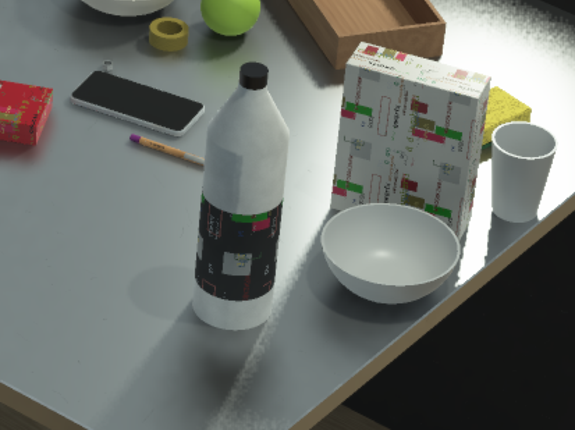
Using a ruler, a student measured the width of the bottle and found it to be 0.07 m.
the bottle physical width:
0.07 m
